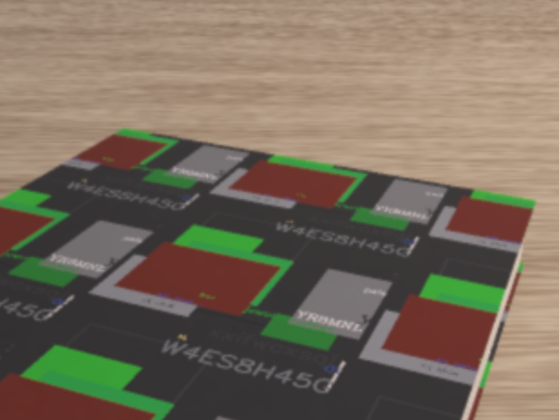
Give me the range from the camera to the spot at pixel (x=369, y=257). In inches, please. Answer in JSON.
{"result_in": 10.2}
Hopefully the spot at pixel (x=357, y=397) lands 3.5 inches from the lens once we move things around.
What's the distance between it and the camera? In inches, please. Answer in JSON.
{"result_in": 7.7}
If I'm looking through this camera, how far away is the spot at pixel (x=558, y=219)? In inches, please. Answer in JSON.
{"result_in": 13.9}
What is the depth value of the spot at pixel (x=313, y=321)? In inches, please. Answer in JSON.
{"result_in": 8.9}
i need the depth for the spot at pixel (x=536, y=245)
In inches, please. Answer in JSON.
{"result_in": 13}
